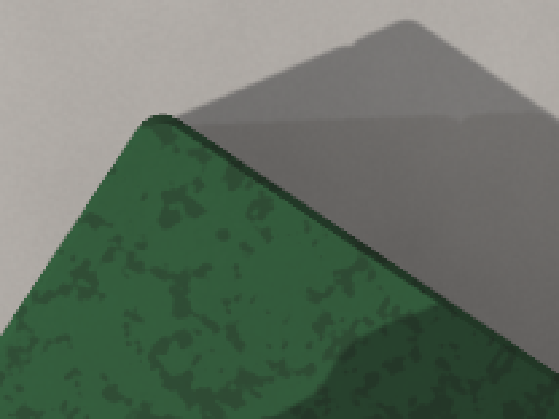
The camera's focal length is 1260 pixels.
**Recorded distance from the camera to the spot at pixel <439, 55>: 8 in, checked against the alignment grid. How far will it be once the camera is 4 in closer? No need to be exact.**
4 in

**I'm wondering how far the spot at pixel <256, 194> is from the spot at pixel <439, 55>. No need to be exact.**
2 in

